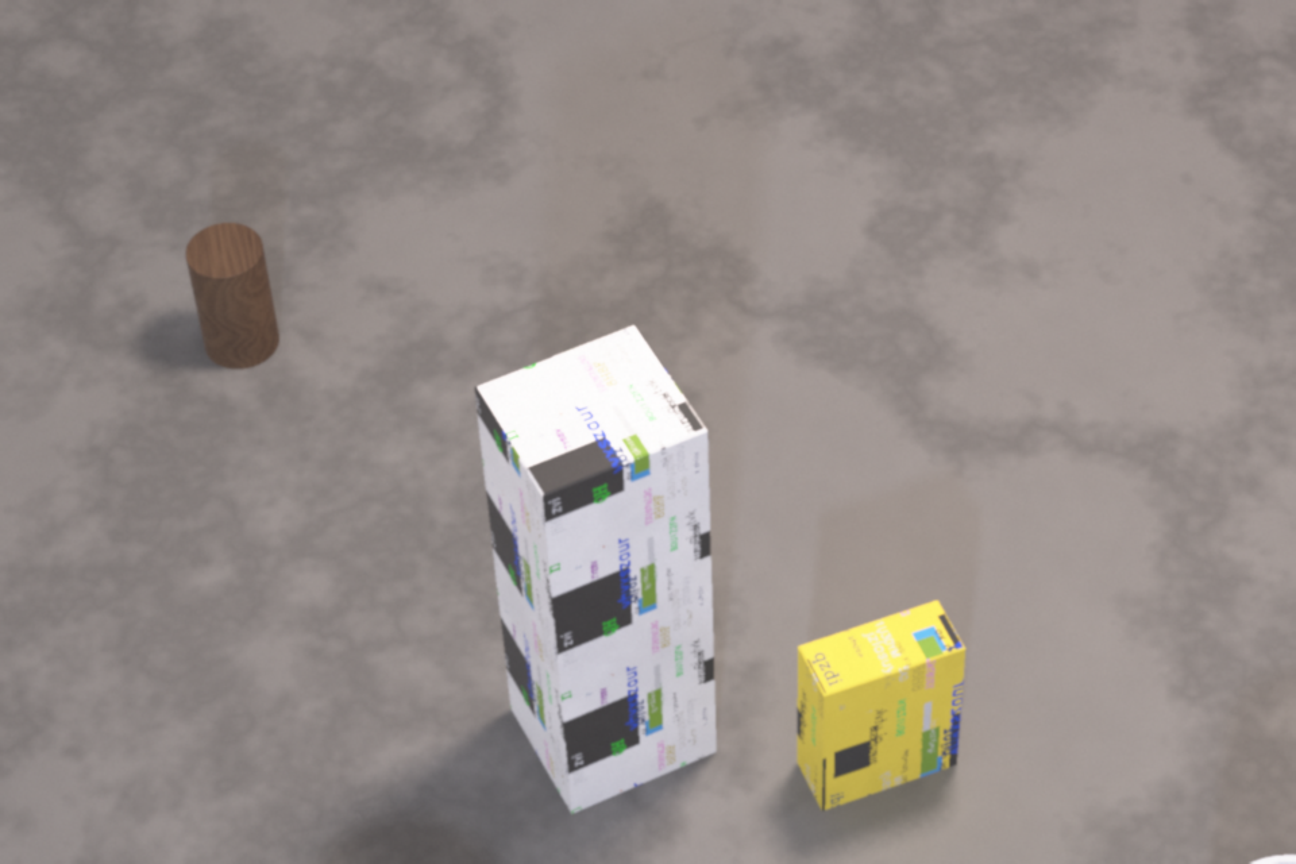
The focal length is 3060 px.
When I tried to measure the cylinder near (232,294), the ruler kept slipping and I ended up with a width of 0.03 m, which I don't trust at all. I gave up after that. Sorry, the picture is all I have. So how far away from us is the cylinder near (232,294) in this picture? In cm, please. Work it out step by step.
Actual span ≈ 3.7 cm
Edges: (196, 303), (270, 288)
Apparent span = √((270 − 196)² + (303 − 288)²) = 76 px
Distance = focal length × actual span / apparent span = 3060 × 3.7 / 76 = 149.0 cm
